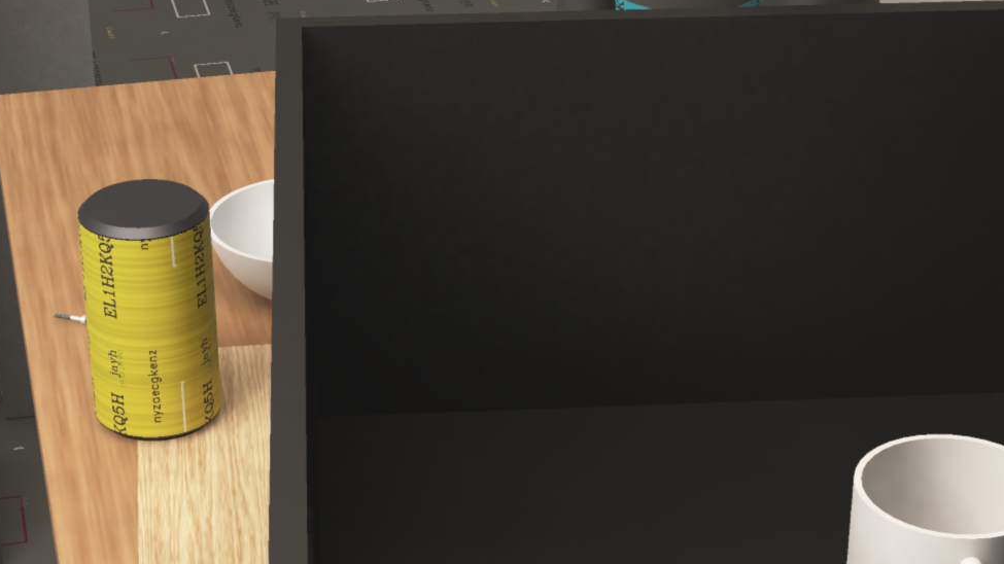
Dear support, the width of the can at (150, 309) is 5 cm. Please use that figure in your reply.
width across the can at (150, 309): 5 cm.
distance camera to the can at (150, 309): 97 cm.
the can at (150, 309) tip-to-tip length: 10 cm.
